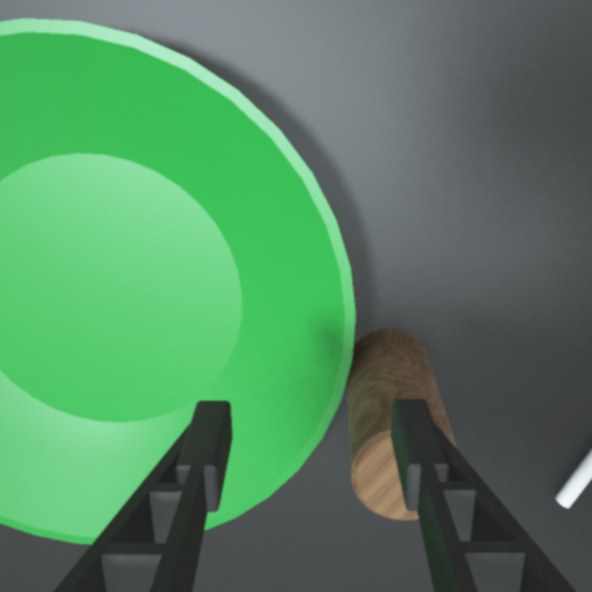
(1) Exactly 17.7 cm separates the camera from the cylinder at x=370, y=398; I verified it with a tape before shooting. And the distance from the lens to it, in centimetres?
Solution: 17.7 cm
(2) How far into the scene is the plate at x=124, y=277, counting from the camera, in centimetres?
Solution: 21.2 cm
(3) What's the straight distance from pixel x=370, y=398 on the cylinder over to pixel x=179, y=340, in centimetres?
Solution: 7.3 cm
